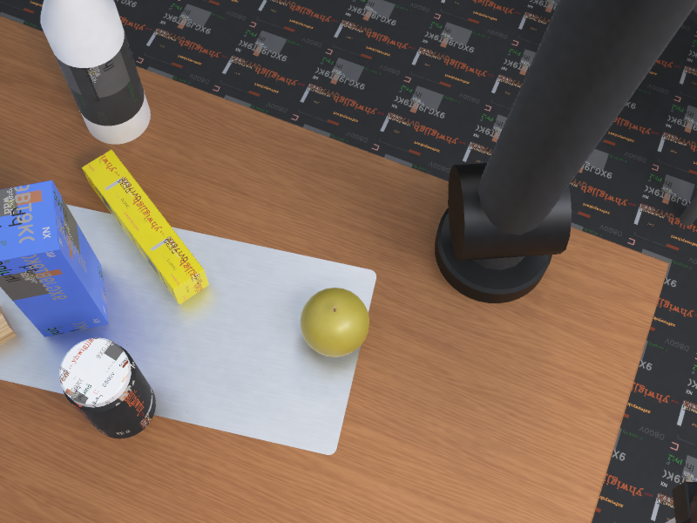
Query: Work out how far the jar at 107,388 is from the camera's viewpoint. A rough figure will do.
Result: 82 centimeters
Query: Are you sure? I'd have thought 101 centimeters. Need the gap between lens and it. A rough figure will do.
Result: 82 centimeters
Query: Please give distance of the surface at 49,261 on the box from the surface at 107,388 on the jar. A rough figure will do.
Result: 12 centimeters
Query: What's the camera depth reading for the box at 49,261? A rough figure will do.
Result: 82 centimeters
